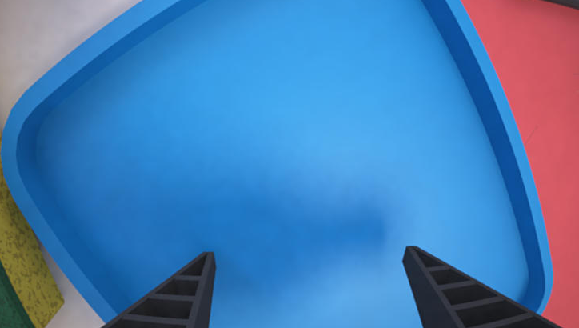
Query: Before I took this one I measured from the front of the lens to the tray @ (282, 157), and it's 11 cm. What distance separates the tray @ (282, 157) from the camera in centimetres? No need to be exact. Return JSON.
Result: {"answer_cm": 11}
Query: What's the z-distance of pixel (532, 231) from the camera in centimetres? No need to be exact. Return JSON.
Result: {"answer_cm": 12}
